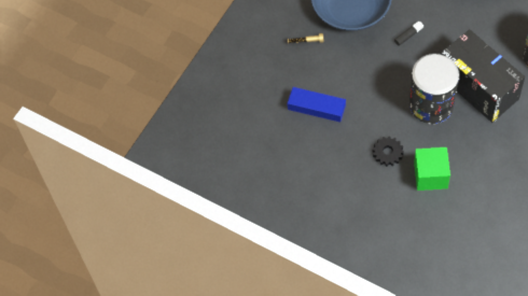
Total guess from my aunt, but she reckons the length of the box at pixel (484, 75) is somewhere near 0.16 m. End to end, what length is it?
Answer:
0.14 m
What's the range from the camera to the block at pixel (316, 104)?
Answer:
1.98 m
